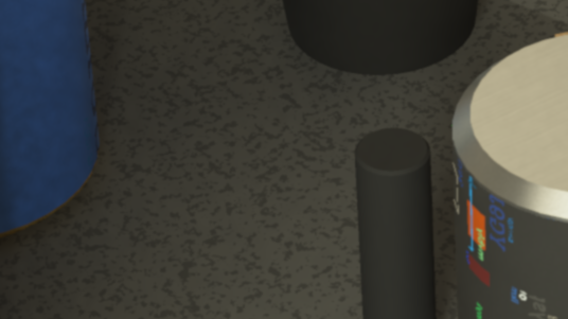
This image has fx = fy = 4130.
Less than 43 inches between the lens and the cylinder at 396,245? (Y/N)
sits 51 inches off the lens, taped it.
N
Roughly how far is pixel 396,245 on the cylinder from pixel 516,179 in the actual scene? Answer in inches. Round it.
6 inches
